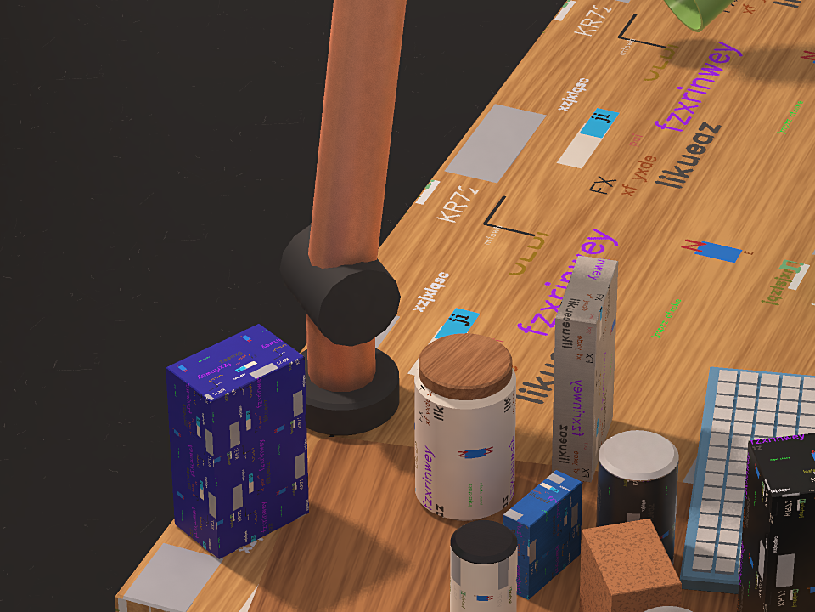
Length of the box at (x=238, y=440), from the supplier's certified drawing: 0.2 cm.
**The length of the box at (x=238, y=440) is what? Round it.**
Roughly 0.2m. The 0.2 cm figure must have the wrong number or unit.

